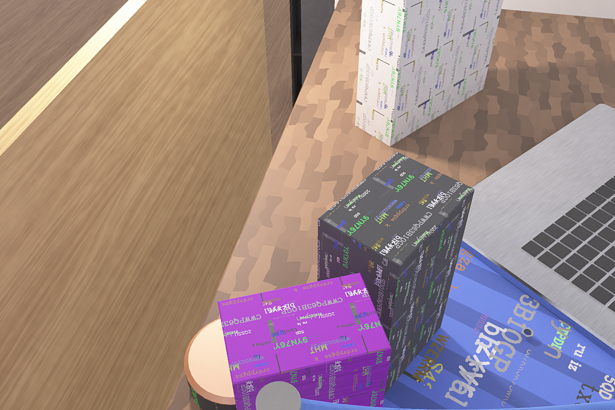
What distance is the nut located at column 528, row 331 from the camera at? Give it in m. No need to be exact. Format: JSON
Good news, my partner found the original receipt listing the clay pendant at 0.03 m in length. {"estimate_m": 0.55}
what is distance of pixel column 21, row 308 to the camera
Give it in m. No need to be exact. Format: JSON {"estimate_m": 0.54}
